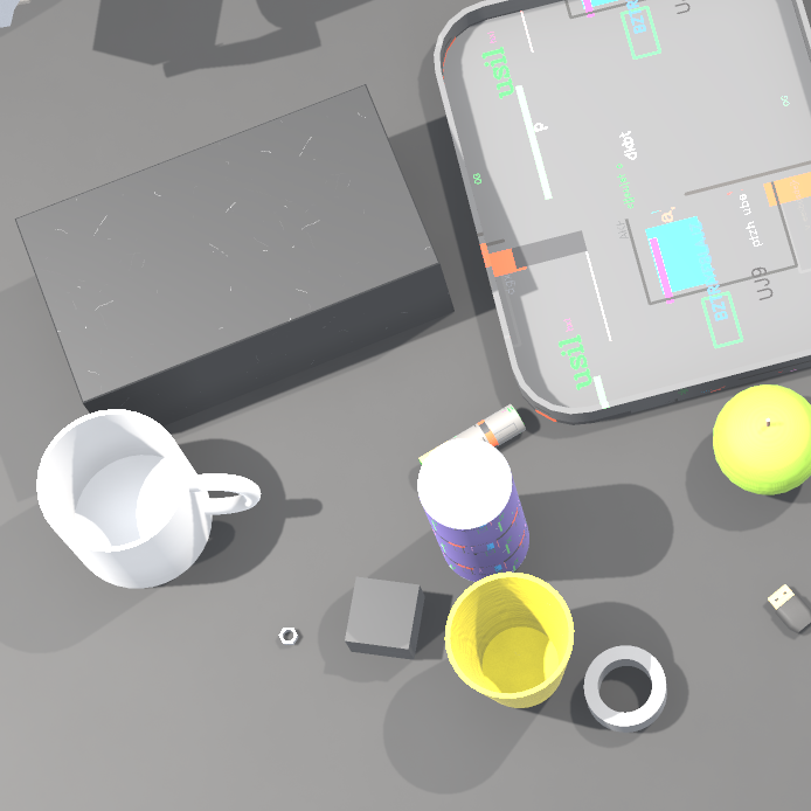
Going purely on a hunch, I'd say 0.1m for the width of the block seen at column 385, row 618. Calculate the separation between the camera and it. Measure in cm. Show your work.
Real size ≈ 4.2 cm
Opposite edges: (349, 612), (419, 623)
Size in pixels = √((419 - 349)² + (623 - 612)²) = 71 px
Focal length ≈ 2990 px
Depth = focal length × real size / size in pixels = 2990 × 4.2 / 71 = 176.9 cm
